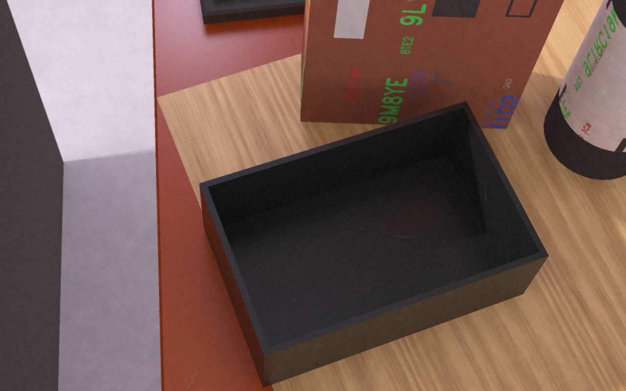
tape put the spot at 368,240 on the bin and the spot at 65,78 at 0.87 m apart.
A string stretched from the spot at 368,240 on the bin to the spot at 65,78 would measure 0.87 m.
